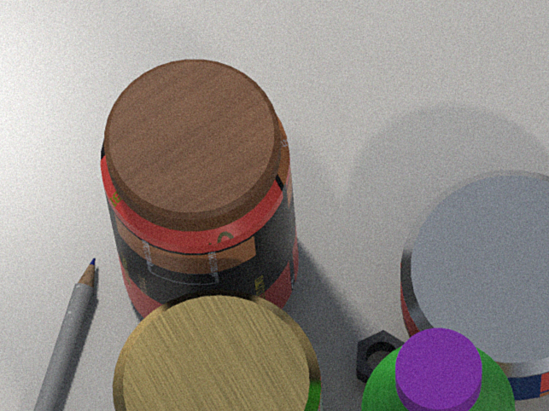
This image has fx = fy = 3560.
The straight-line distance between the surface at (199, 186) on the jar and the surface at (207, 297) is 4cm.
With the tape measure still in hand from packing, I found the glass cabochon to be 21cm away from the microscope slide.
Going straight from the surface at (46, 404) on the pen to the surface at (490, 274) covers 18cm.
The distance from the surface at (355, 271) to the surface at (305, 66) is 9cm.
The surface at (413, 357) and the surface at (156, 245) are 12cm apart.
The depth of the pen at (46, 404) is 136cm.
